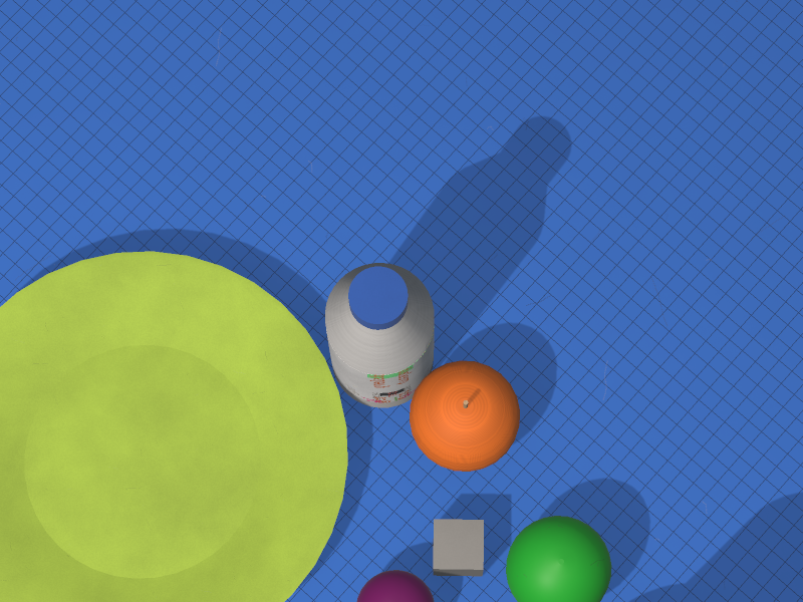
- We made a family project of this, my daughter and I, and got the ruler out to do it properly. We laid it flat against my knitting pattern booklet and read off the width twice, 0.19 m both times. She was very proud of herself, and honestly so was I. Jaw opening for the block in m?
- Approx. 0.03 m.
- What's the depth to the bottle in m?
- Approx. 1.34 m.
